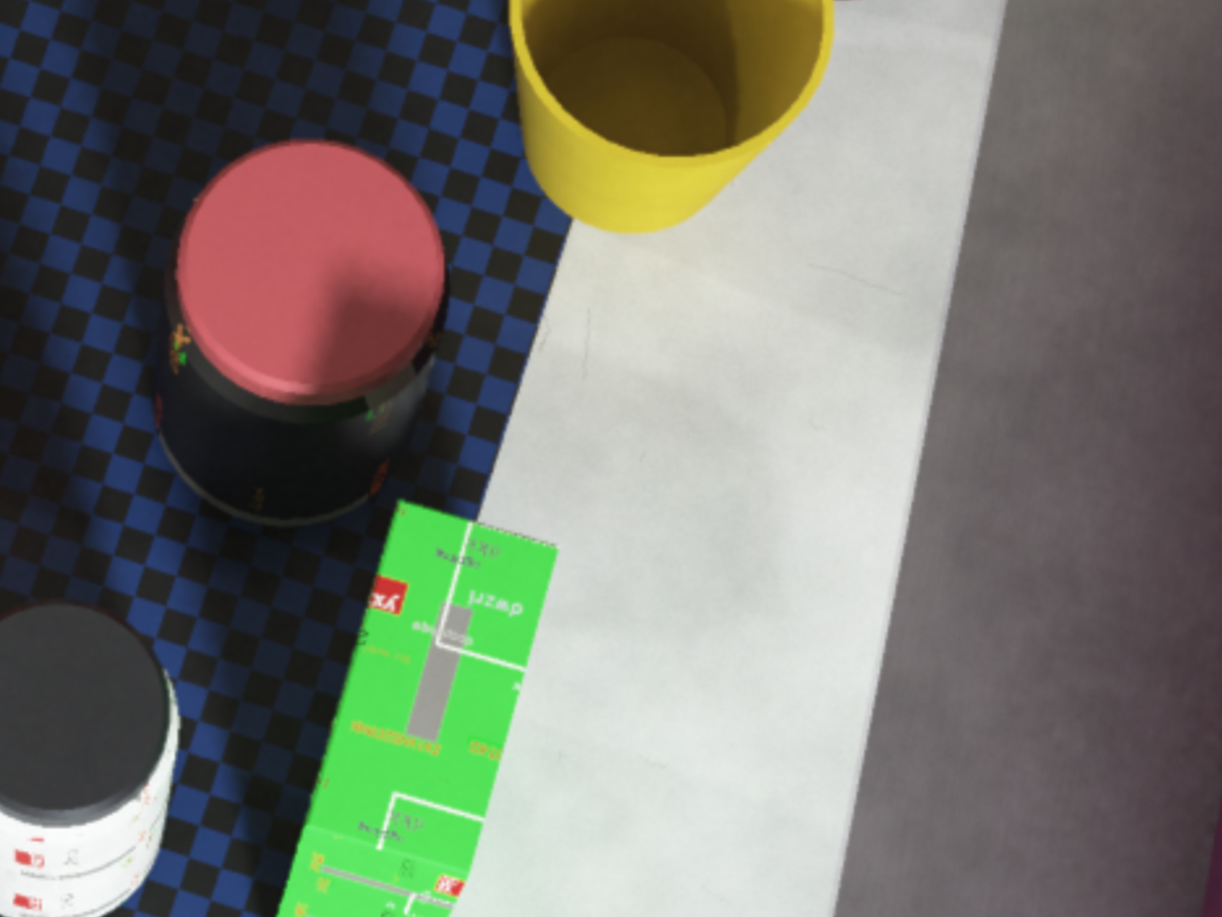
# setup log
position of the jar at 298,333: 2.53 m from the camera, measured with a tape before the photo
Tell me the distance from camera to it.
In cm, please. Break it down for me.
Distance = 253.0 cm, as given
No estimate is needed, so the answer is 253.0 cm.
